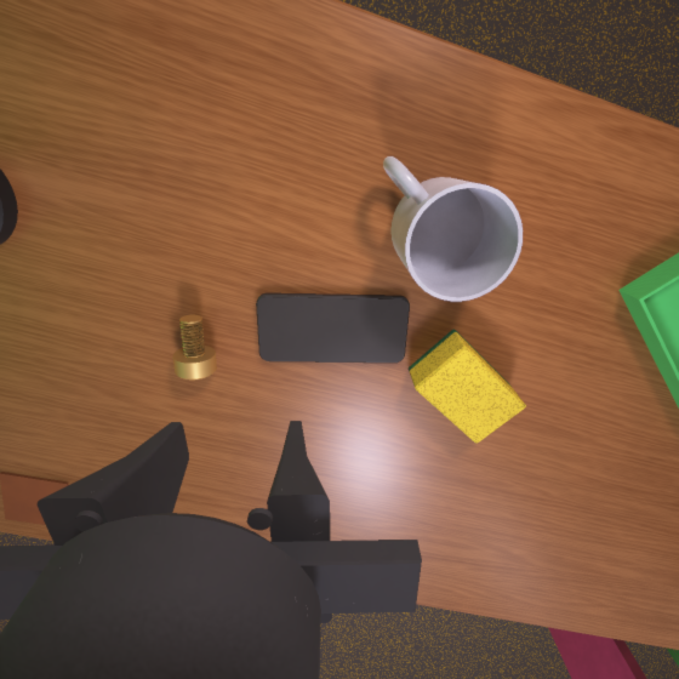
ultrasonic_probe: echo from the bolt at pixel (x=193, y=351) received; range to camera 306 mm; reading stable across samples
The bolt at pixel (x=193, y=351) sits 306 mm from the camera.
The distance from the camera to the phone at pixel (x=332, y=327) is 317 mm.
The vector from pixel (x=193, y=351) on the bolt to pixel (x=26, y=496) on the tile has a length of 246 mm.
